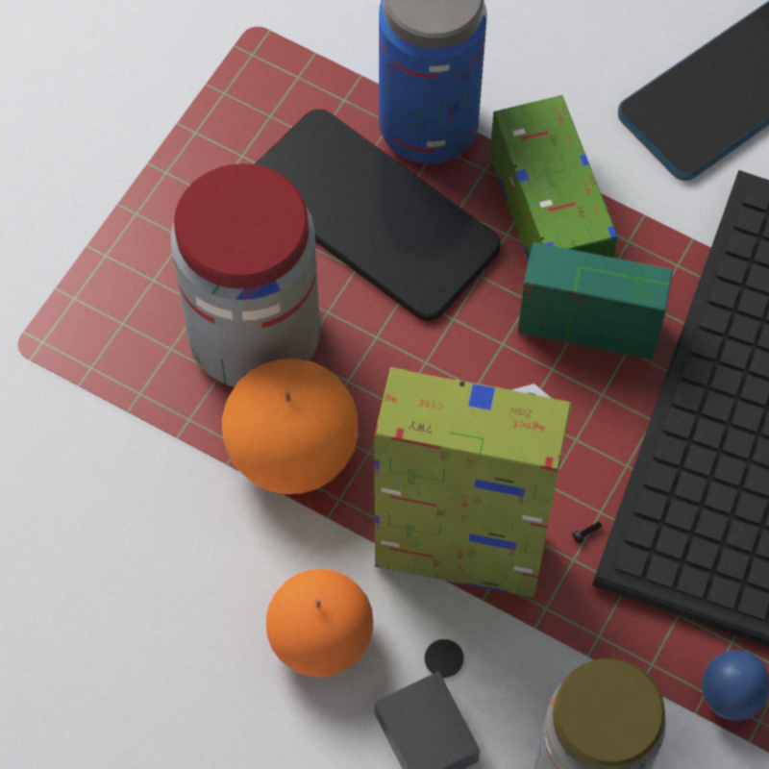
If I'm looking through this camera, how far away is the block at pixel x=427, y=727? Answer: 1195 mm
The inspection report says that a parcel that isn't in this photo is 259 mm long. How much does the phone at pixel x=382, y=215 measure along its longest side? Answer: 159 mm
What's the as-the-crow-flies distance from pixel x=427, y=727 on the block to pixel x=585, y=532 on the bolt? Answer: 158 mm
